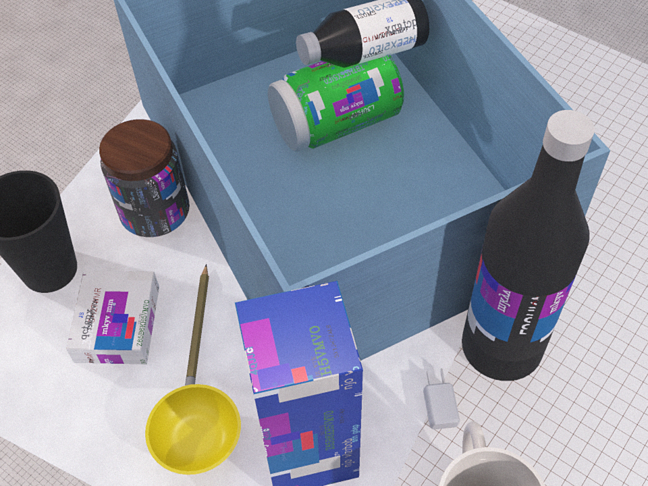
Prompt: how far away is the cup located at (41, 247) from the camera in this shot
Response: Depth: 786 mm.

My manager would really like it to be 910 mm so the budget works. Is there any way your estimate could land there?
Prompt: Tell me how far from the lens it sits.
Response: It's roughly 786 mm from the lens.

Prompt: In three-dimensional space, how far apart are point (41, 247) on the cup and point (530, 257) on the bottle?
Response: About 433 mm, straight-line.

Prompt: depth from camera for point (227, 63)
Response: Approximately 999 mm.

